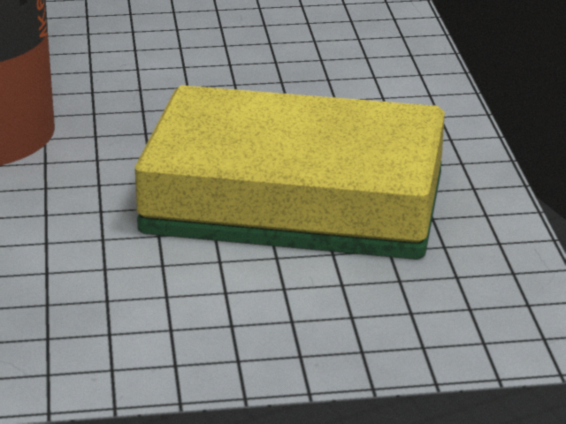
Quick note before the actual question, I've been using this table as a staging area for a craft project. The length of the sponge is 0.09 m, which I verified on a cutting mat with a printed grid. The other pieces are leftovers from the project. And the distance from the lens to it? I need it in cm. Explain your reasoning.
Actual span = 9.0 cm (given)
Opposite edges: (140, 156), (437, 183)
Apparent span = √((437 − 140)² + (183 − 156)²) = 298 px
Focal length ≈ 1650 px
Depth = focal length × actual span ÷ apparent span = 1650 × 9.0 ÷ 298 = 49.8 cm
